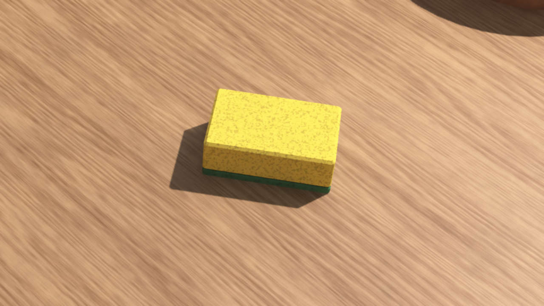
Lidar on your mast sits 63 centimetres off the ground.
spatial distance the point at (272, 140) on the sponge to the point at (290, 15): 19.5 centimetres
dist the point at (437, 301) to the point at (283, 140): 15.9 centimetres
